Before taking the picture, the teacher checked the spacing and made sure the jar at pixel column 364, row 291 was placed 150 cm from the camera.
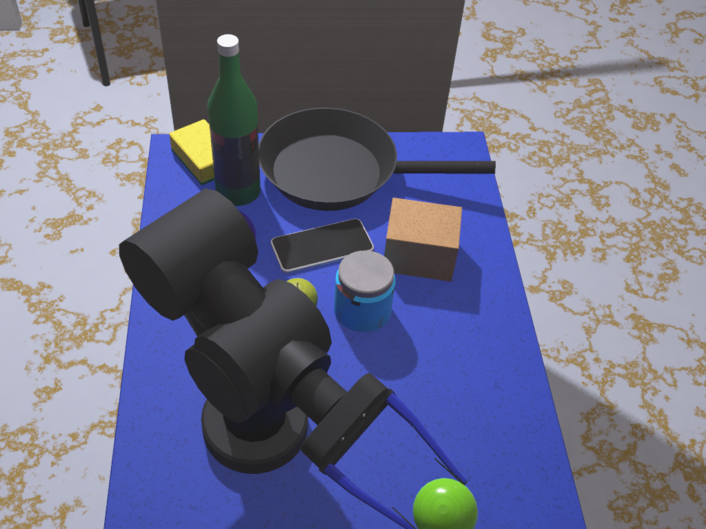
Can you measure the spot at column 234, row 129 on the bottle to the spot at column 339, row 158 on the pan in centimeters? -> 32.8 cm.
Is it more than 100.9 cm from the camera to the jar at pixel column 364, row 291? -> Yes.
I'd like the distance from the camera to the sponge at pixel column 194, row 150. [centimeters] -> 181.5 cm.
